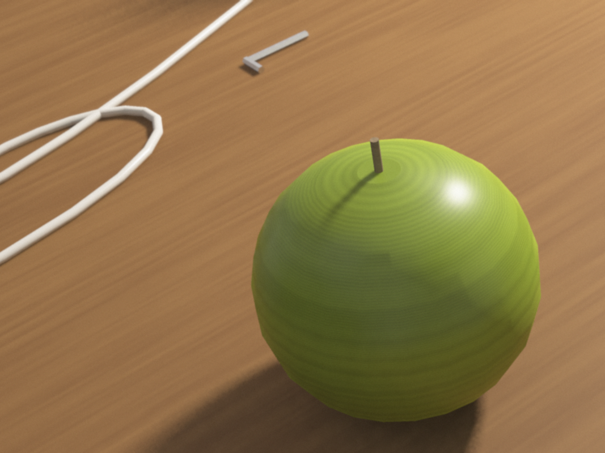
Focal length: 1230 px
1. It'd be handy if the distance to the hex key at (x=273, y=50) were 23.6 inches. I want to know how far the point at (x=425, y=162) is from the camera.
About 13.4 inches.
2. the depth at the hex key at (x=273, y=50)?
About 22.2 inches.
